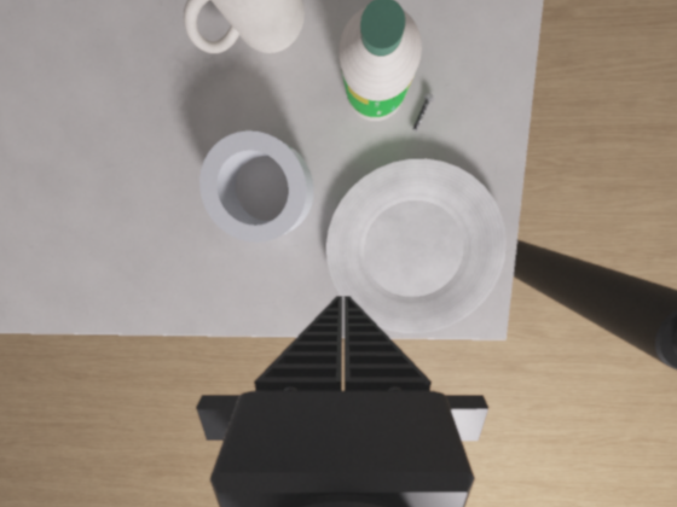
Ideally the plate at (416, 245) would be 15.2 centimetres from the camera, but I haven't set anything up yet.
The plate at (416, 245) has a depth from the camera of 36.6 centimetres.
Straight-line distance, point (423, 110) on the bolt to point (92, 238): 43.2 centimetres.
